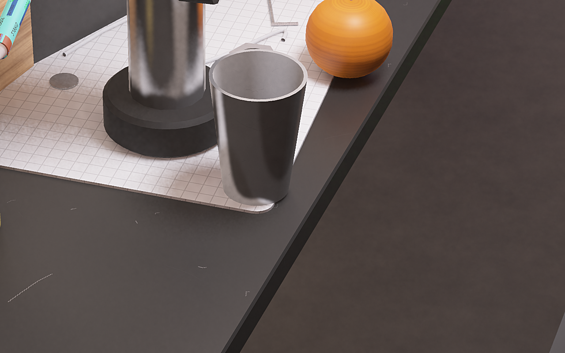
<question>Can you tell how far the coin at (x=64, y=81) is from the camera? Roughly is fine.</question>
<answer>1.6 metres</answer>
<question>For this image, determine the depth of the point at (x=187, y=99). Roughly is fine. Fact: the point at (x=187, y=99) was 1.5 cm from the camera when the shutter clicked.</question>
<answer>1.5 cm can't be right. It looks like about 1.5 metres.</answer>
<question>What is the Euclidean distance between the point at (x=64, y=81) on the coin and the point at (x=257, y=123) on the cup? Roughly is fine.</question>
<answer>0.3 metres</answer>
